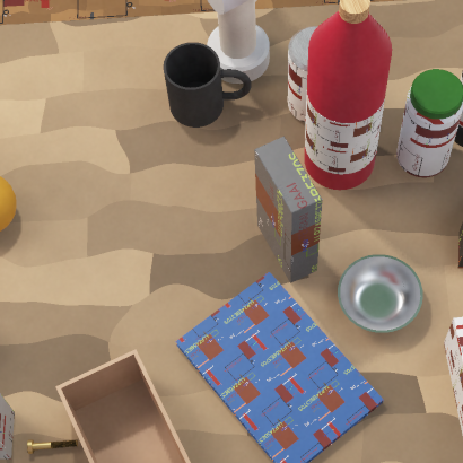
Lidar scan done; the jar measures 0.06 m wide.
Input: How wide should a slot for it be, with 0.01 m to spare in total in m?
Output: 0.07
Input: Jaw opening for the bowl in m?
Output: 0.09
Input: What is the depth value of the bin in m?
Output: 1.16
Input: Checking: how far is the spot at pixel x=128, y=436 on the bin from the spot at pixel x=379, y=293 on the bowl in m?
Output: 0.32
